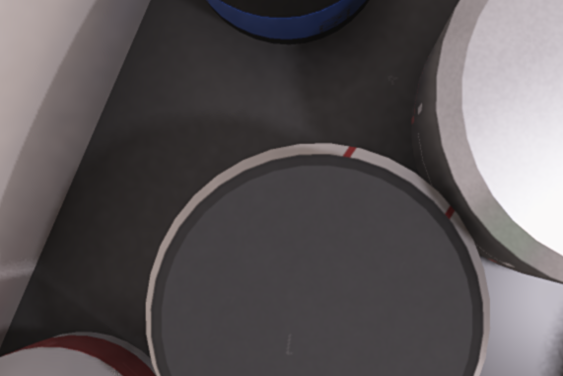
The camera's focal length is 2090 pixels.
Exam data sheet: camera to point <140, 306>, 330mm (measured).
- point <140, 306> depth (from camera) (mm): 330
